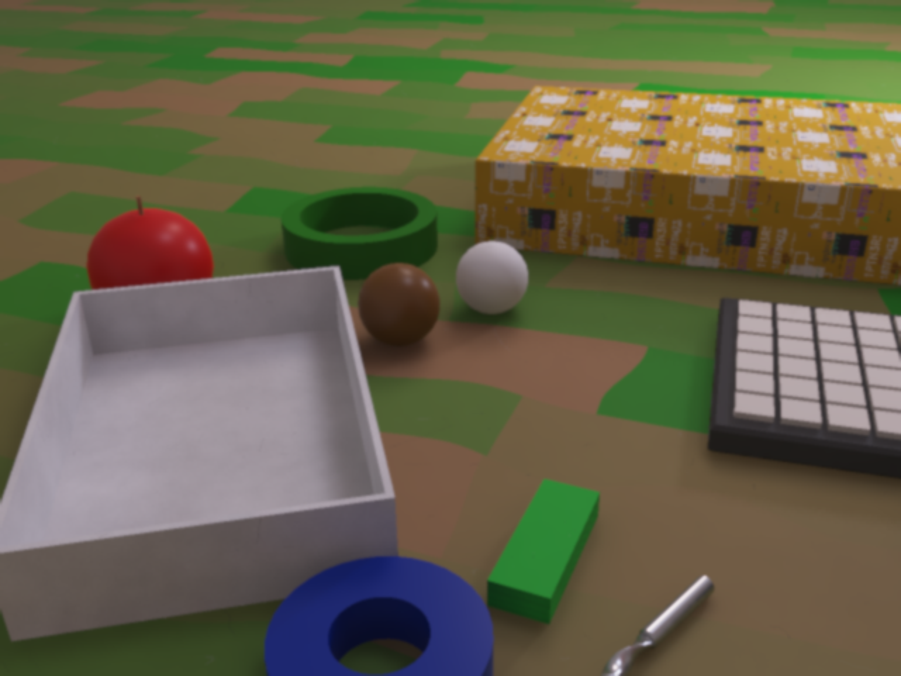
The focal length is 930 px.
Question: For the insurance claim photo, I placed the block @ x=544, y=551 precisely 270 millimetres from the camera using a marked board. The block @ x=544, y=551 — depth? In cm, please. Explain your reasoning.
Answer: Distance ≈ 27.0 cm (from the question)
No estimate is needed, so the answer is 27.0 cm.
